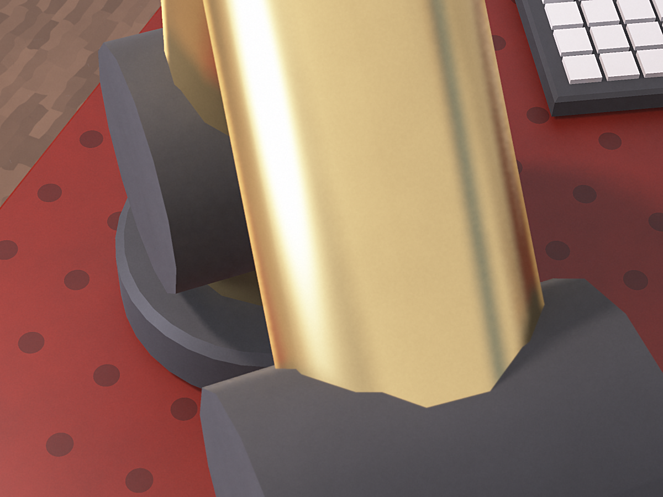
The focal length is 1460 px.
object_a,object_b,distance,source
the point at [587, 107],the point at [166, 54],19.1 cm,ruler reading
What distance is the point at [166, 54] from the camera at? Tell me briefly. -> The camera is 38.6 cm from the point at [166, 54].
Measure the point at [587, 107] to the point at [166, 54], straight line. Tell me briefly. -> I get 19.1 cm.
